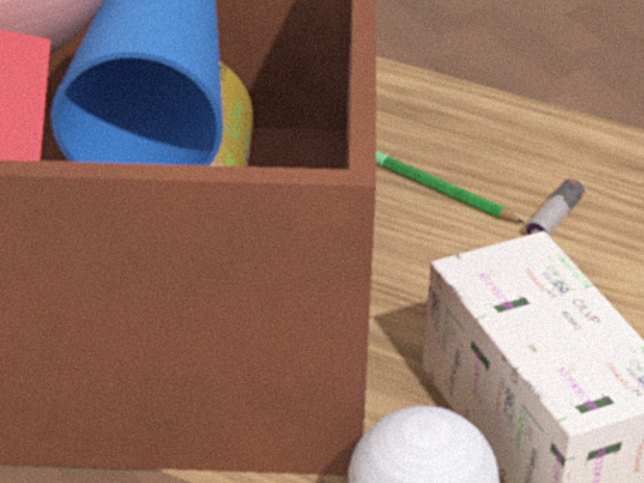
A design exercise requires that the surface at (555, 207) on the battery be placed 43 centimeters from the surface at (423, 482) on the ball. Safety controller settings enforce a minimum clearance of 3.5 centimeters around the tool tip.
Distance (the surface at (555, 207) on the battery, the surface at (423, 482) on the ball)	27.5 centimeters.
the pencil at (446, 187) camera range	94.5 centimeters.
